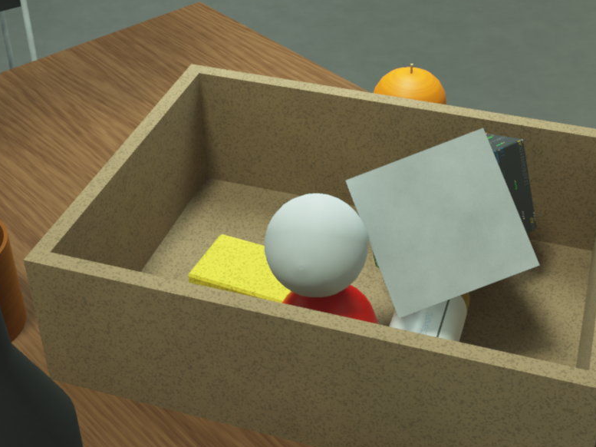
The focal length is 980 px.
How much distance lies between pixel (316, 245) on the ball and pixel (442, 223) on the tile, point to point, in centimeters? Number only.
10.1
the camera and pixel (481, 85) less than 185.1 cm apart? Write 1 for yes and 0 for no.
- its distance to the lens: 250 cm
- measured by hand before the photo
0
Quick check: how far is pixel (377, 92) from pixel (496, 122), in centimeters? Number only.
21.1
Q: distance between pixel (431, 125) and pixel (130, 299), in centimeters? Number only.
34.3
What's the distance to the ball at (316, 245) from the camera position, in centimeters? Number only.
70.8
